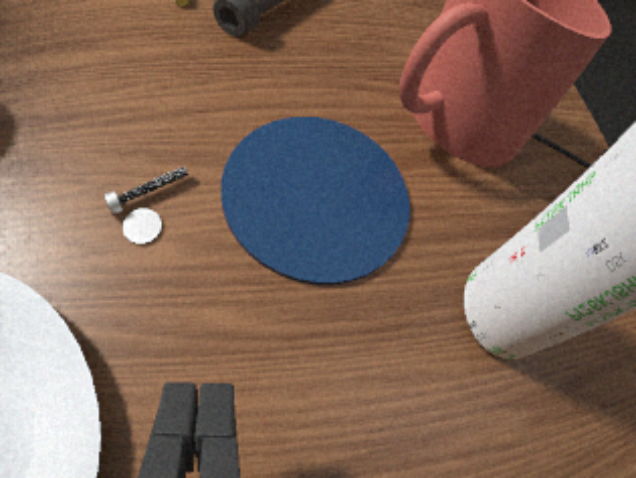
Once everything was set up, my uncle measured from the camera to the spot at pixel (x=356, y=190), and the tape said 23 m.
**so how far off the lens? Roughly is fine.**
Roughly 23 cm. The 23 m figure must have the wrong number or unit.

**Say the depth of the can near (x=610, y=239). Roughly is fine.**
about 12 cm

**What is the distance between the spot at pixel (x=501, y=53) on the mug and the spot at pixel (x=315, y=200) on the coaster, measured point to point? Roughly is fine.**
about 12 cm

